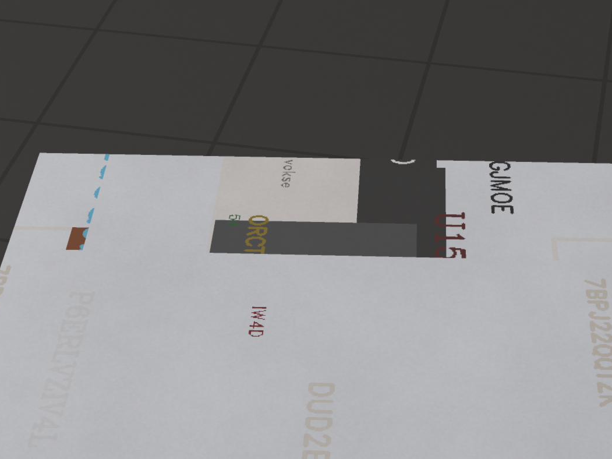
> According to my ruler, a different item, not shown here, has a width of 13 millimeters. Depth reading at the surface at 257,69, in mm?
458
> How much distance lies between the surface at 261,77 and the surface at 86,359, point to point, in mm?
140
